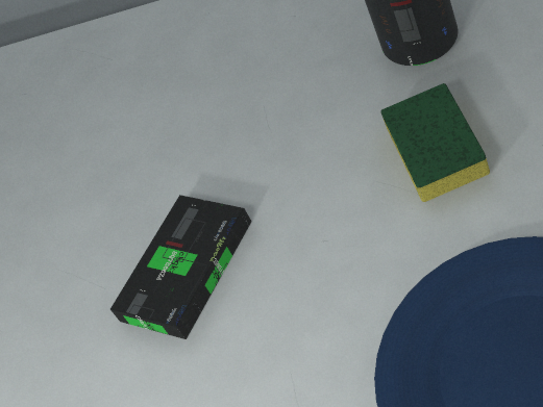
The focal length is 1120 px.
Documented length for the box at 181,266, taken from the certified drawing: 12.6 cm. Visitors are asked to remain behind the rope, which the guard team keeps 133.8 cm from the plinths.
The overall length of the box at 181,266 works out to 12.6 cm.
